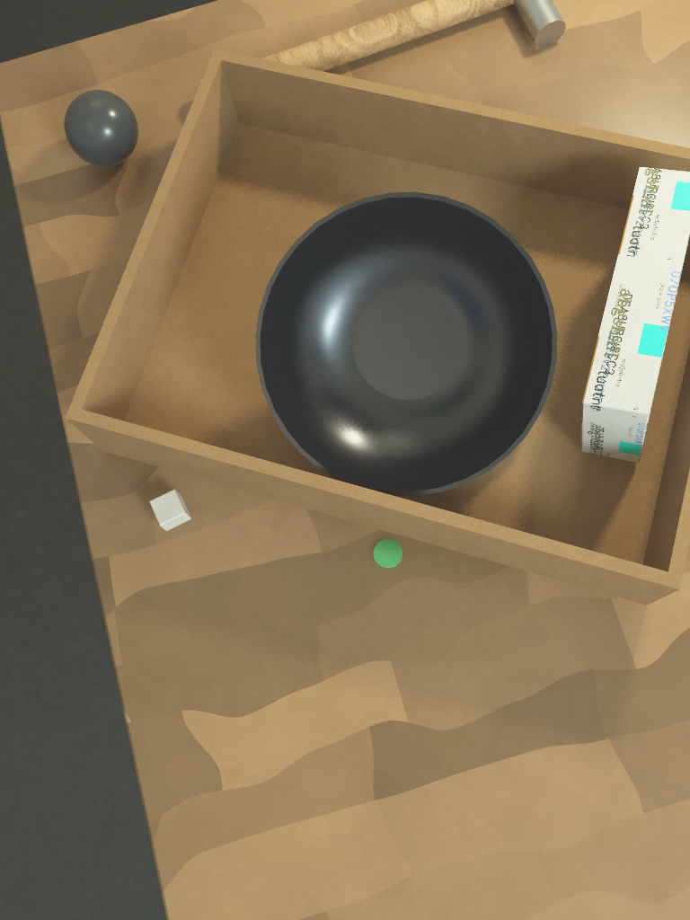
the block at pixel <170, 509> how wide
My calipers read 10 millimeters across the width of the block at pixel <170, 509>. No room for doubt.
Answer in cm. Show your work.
Real size ≈ 1.0 cm (your figure)
So the width is 1.0 cm.
